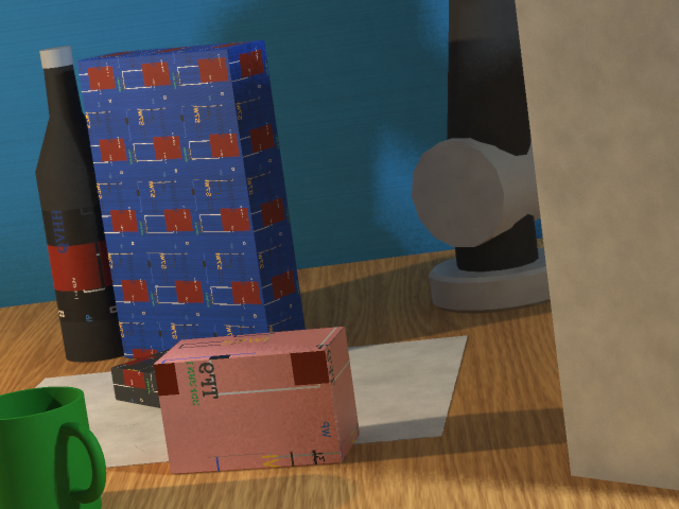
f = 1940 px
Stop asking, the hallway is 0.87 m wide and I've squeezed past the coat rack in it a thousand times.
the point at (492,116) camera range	1.83 m.
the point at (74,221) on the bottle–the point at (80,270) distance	0.05 m.
